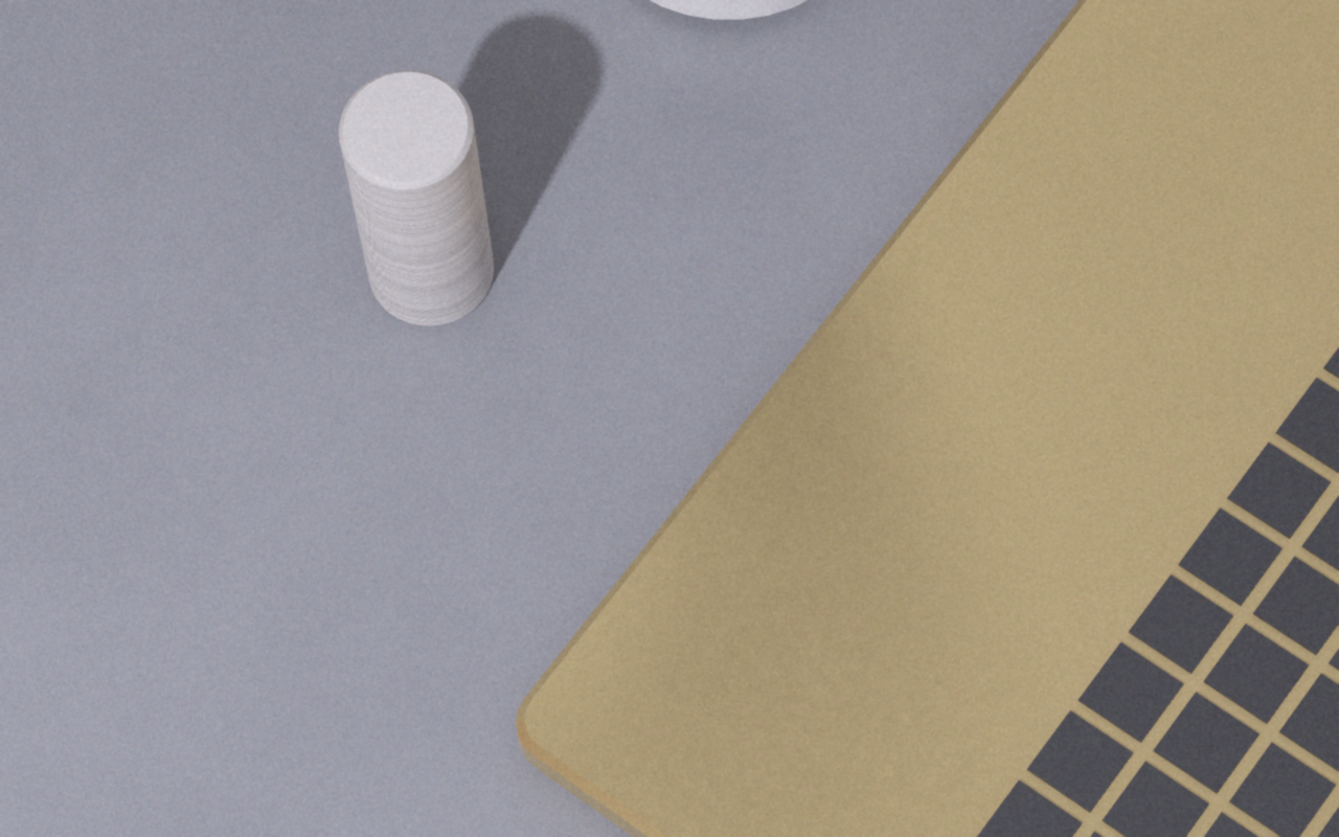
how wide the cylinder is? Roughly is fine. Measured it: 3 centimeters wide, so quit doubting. 3 centimeters
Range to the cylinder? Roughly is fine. 92 centimeters
